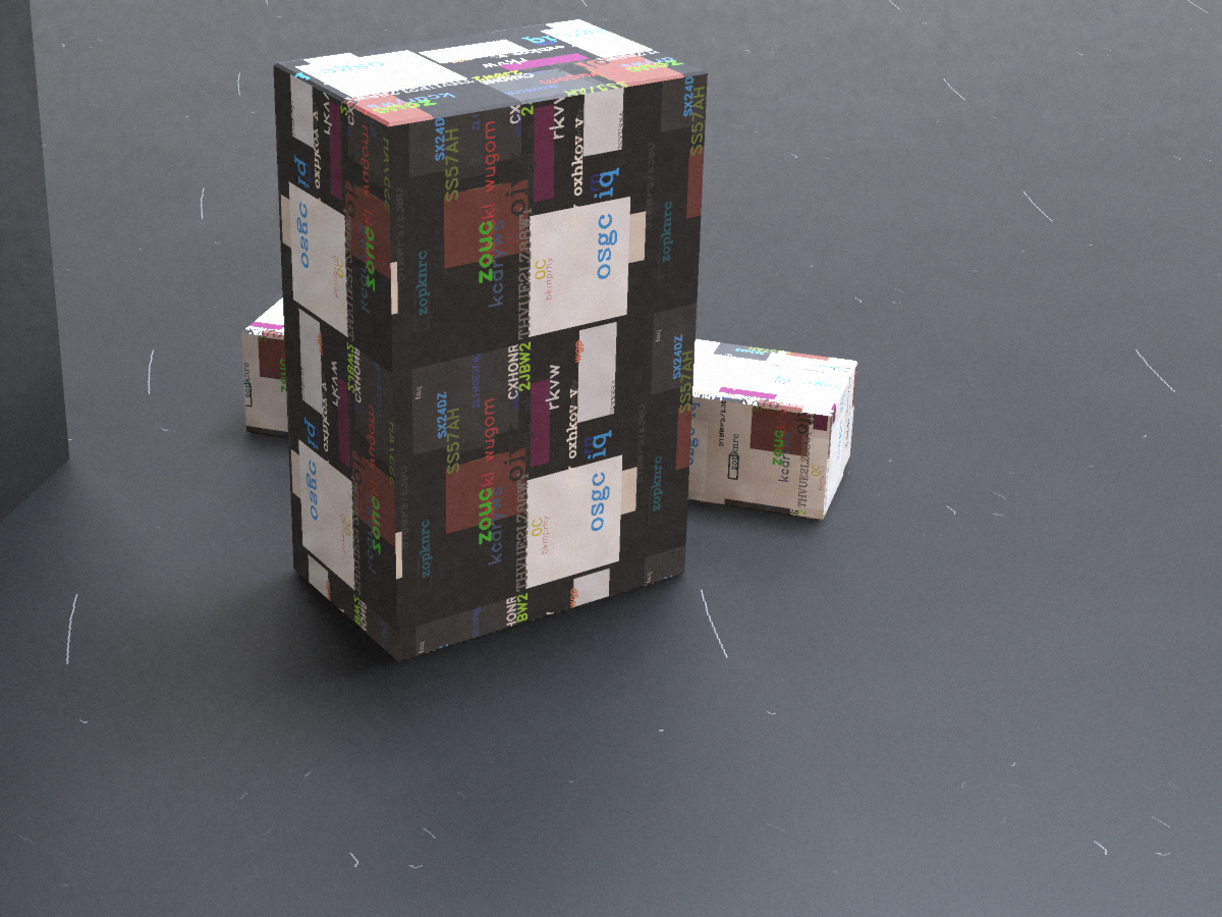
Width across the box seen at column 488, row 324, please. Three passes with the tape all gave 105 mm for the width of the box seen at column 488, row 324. 105 mm
